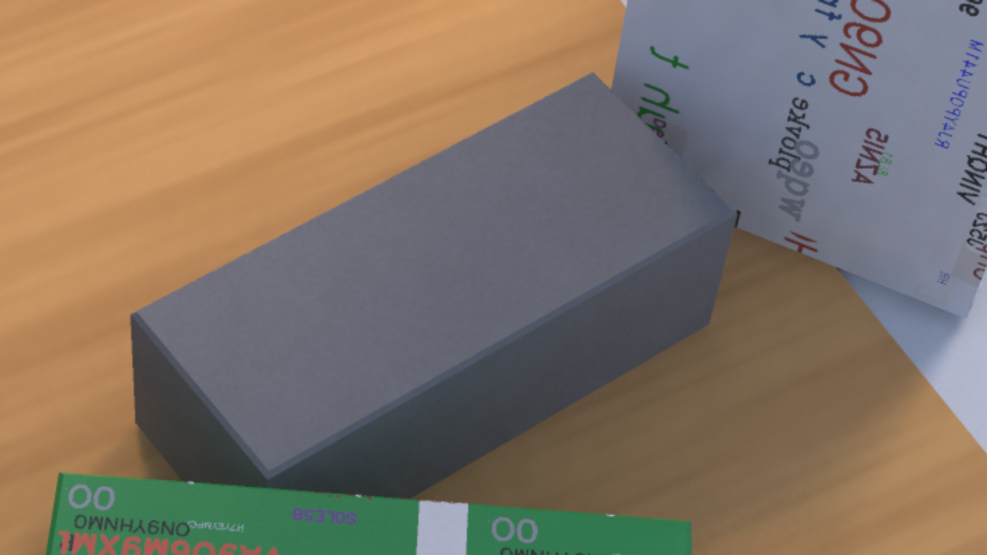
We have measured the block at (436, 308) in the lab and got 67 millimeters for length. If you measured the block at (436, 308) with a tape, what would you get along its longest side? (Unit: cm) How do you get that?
Physical size = 6.7 cm (your figure)
So the length is 6.7 cm.
